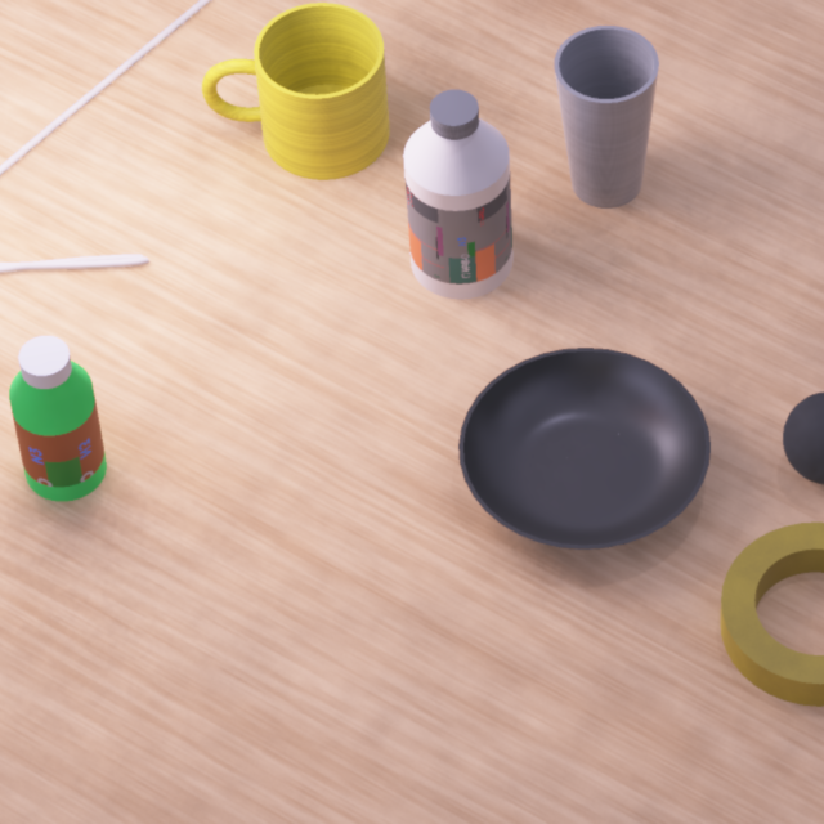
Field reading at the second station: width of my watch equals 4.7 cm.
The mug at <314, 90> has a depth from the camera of 251 cm.
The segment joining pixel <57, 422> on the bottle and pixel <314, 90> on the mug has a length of 37 cm.
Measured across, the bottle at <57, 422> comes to 5 cm.
